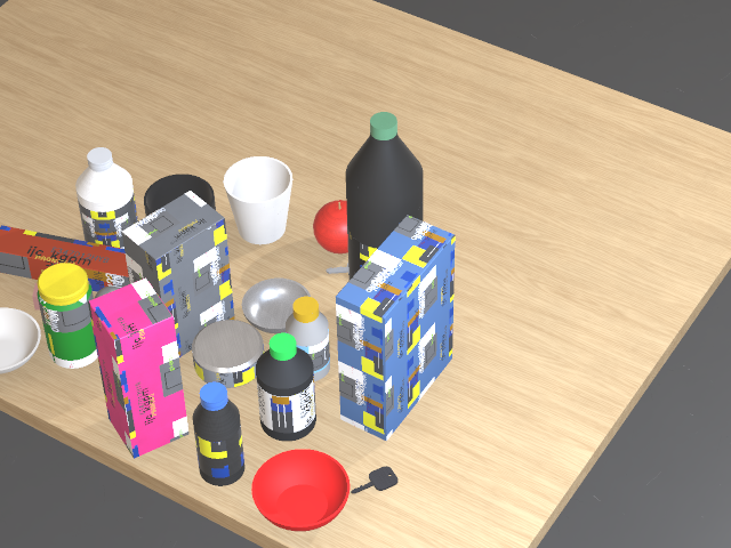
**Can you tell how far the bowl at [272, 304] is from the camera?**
231 cm or so.

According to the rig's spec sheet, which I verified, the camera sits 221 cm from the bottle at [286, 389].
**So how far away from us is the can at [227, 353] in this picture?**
It's 233 cm away.

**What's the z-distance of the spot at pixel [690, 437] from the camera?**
328 cm.

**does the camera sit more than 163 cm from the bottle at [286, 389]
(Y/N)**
Y

